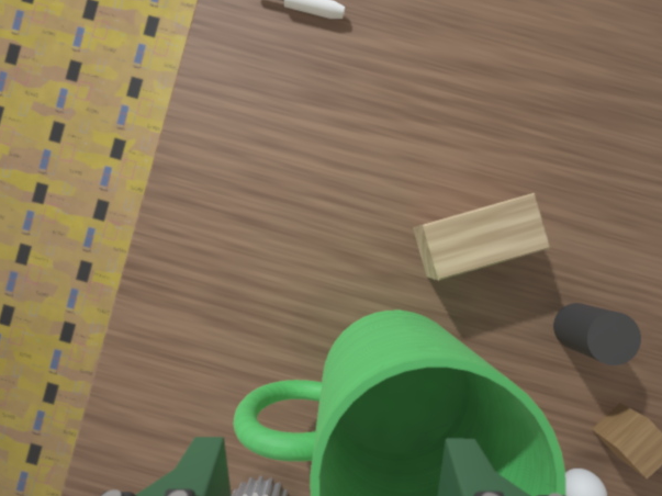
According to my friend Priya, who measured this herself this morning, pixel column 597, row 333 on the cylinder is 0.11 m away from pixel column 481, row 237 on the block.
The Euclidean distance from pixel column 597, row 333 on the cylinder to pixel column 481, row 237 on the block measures 0.11 m.
